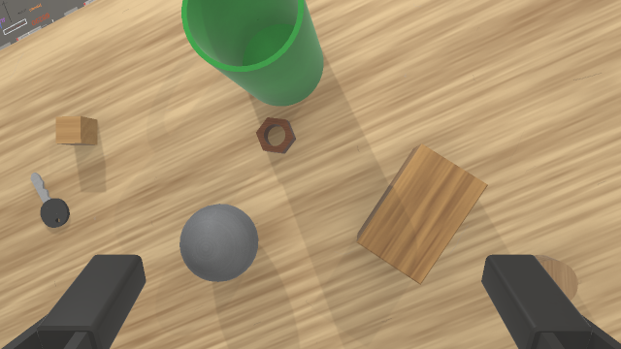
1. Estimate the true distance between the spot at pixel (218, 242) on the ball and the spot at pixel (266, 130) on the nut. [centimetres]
9.5 cm.
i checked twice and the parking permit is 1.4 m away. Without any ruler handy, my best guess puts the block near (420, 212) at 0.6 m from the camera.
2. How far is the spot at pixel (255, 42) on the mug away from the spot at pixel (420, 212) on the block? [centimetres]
18.3 cm.
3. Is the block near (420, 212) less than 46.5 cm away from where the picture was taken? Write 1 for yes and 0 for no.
1
